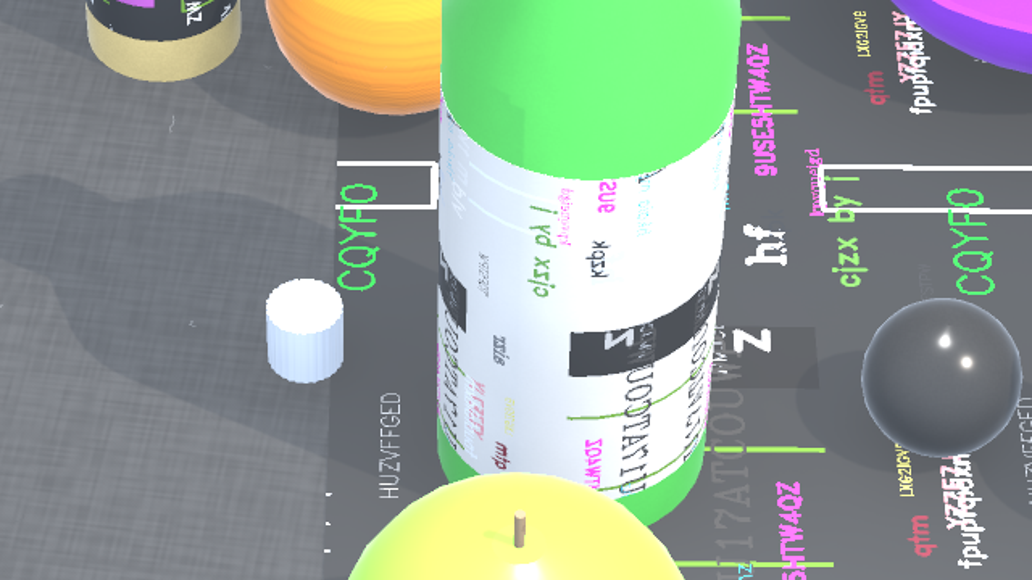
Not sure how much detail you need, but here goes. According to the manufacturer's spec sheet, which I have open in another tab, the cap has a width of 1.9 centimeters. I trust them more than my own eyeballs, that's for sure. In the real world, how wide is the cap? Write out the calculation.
Physical size: about 1.9 cm (from the question)
There's nothing to calculate: the width is 1.9 cm.
